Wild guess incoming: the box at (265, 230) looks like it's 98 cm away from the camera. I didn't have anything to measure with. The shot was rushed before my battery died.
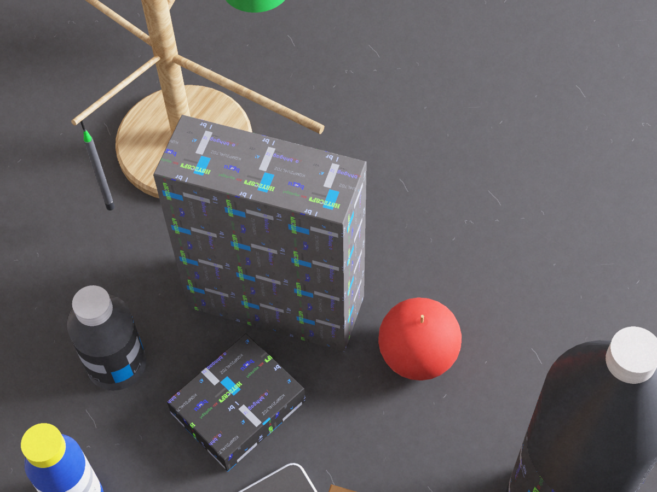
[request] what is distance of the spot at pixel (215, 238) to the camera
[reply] 92.5 cm
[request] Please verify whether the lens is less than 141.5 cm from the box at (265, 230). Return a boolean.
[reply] true
